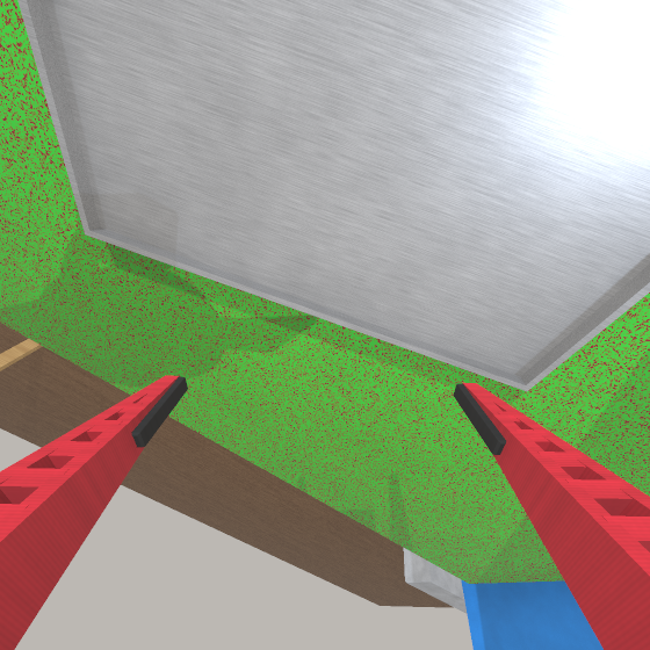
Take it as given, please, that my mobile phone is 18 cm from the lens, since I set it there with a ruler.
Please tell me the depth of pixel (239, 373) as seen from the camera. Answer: 21.3 cm
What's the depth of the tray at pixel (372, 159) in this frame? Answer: 11.1 cm
